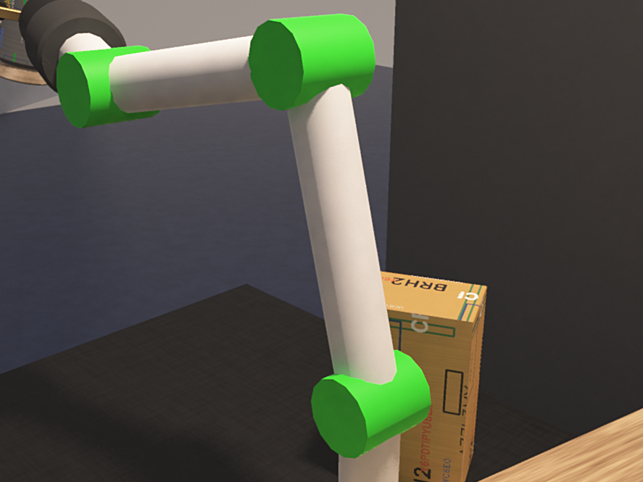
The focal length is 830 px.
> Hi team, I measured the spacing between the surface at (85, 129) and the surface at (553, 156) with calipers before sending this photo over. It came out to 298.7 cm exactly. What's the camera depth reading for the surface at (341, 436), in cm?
42.6 cm from the camera.
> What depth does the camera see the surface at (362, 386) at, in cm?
That's 41.6 cm.
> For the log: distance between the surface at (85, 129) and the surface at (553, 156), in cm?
According to the information above, 298.7 cm.
